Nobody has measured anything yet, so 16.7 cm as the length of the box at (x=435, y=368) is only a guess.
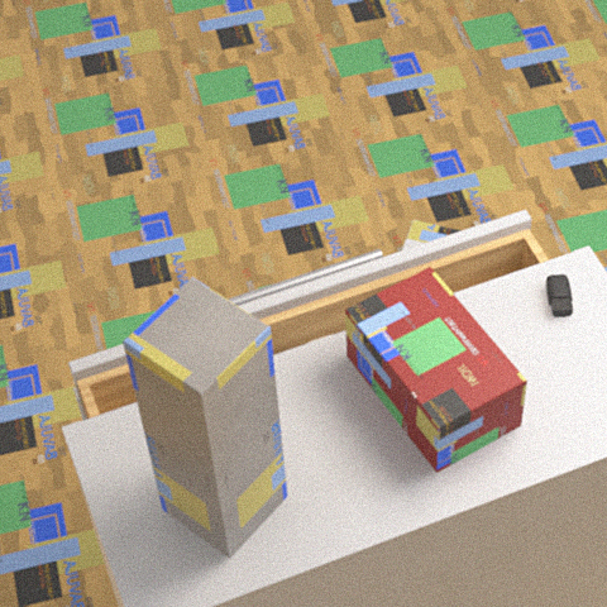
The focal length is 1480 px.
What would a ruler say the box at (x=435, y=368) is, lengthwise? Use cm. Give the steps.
Distance ≈ 114.3 cm
Endpoints: (378, 292), (492, 440)
Apparent size = √((492 - 378)² + (440 - 292)²) = 187 px
Physical size = distance × apparent size / focal length = 114.3 × 187 / 1480 = 14.4 cm
